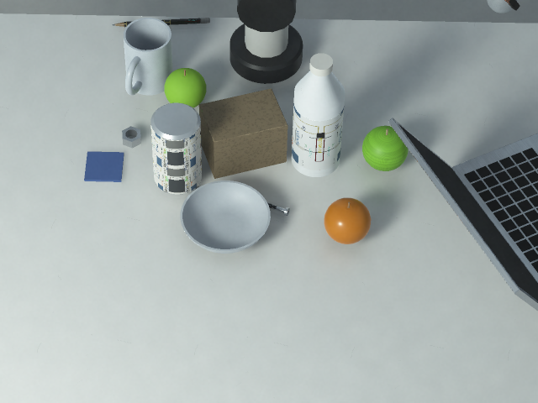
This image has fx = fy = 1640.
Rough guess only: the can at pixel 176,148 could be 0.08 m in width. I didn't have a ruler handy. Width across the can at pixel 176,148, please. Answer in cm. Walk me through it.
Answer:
Depth ≈ 218.3 cm
Opposite edges: (152, 149), (201, 147)
Apparent size = sqrt((201 - 152)^2 + (149 - 147)^2) = 49 px
Actual size = depth * apparent size / focal length = 218.3 * 49 / 1640 = 6.5 cm
